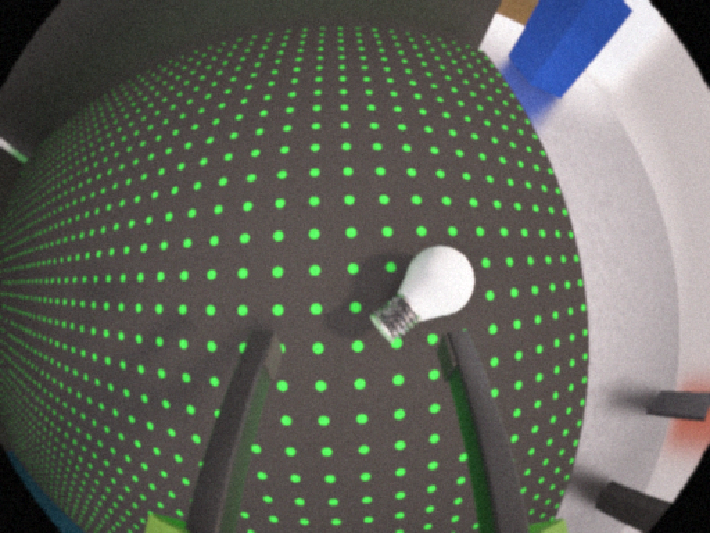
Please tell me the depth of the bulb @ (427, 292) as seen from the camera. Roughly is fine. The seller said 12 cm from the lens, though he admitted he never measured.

Relative to the camera, the bulb @ (427, 292) sits at a depth of 16 cm.

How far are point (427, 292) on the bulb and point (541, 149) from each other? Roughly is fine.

Straight-line distance, point (427, 292) on the bulb to point (541, 149): 31 cm.

